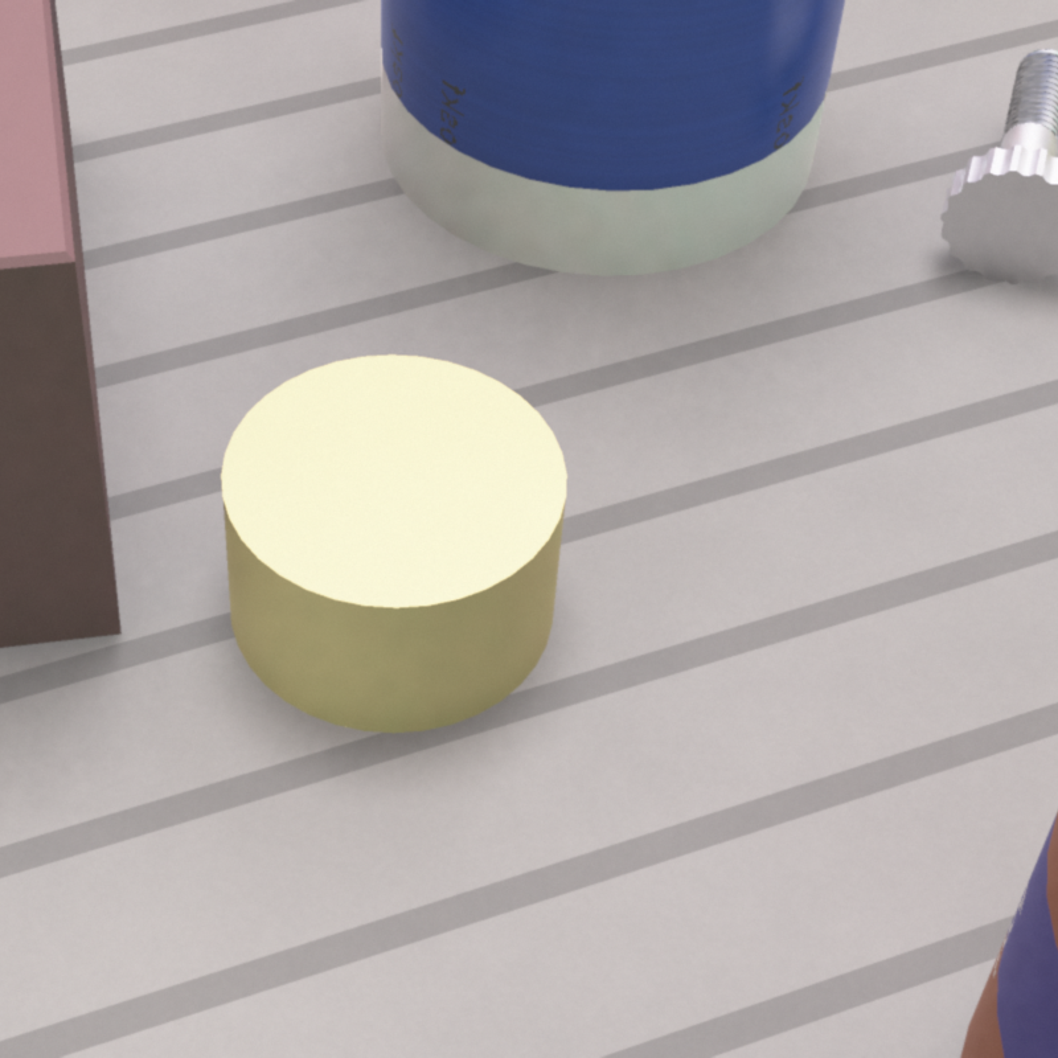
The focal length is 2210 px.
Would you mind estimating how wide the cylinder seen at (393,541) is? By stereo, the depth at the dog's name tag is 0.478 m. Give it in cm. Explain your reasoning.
Depth ~ 24.4 cm
Endpoints: (226, 544), (560, 544)
Span in pixels = 560 - 226 = 334 px
Physical span = depth * span in pixels / focal length = 24.4 * 334 / 2210 = 3.7 cm
